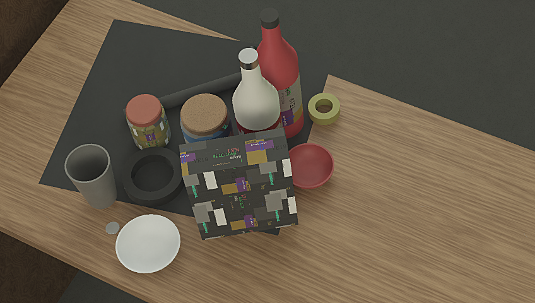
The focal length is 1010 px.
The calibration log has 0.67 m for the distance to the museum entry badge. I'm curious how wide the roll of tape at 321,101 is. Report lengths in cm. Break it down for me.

Depth: about 181.6 cm
Endpoints: (308, 108), (339, 108)
Size in pixels = 339 - 308 = 31 px
Real size = depth * size in pixels / focal length = 181.6 * 31 / 1010 = 5.6 cm
